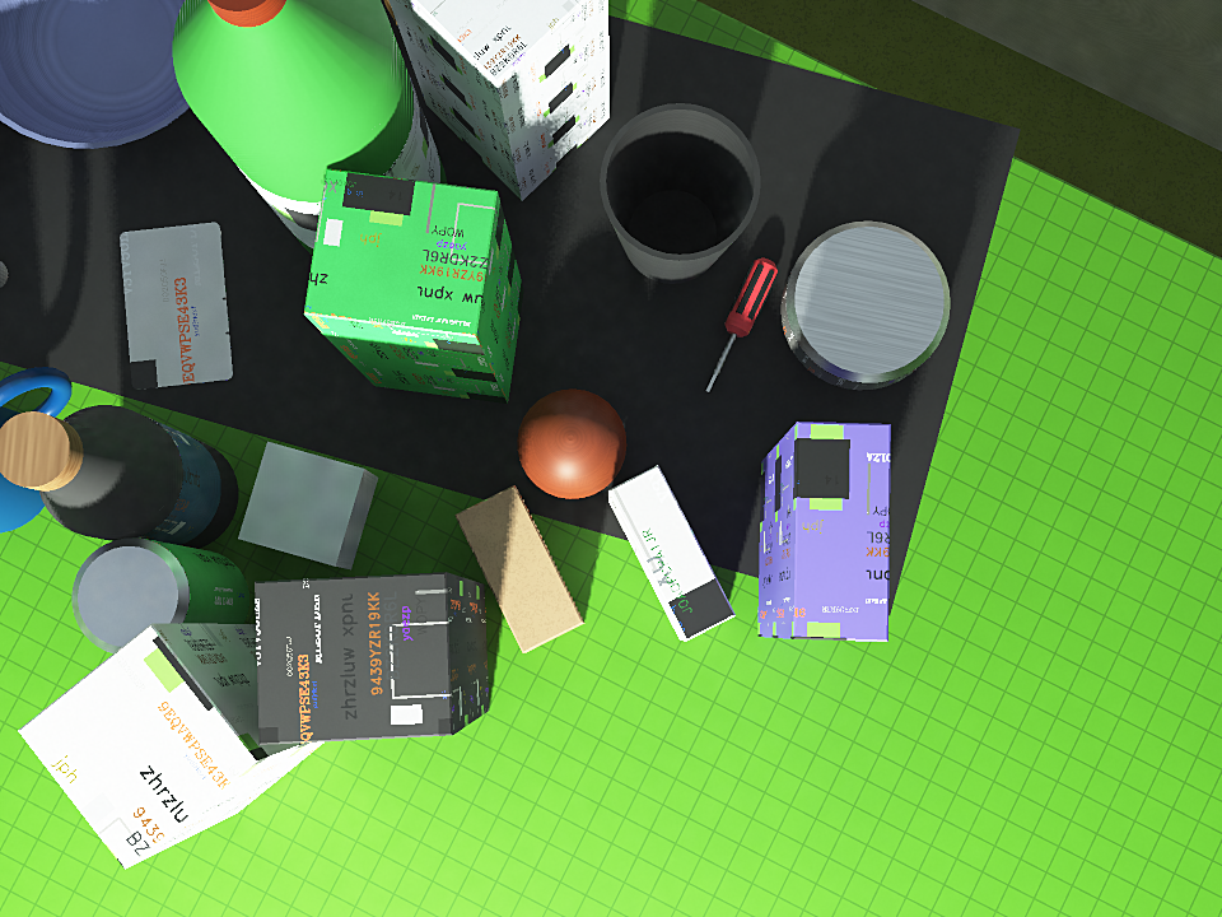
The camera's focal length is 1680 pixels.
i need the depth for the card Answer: 89.8 cm
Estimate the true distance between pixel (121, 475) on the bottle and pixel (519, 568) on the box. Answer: 21.3 cm
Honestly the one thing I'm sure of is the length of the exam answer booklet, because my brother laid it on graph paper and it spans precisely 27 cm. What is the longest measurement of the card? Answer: 8.5 cm
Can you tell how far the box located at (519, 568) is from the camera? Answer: 84.6 cm
